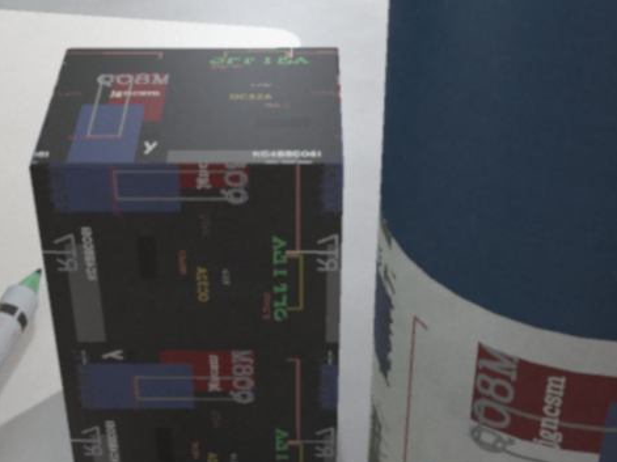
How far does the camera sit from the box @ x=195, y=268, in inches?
Roughly 13.5 in.
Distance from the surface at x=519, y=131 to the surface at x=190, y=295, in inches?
Roughly 6.3 in.
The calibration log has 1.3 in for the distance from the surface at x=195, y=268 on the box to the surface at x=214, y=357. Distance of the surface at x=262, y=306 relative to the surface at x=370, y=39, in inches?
Roughly 13.7 in.
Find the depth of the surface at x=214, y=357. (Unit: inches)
Roughly 14.9 in.
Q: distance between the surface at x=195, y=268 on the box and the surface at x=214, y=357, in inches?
1.3 in.
